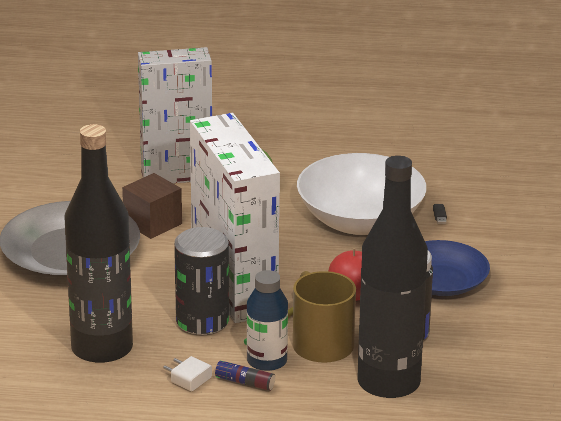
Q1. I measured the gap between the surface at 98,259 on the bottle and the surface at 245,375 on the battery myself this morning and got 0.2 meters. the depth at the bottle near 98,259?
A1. Roughly 2.2 meters.

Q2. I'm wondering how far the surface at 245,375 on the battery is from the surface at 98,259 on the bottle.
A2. 0.2 meters.

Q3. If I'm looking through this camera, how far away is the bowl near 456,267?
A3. Roughly 2.4 meters.

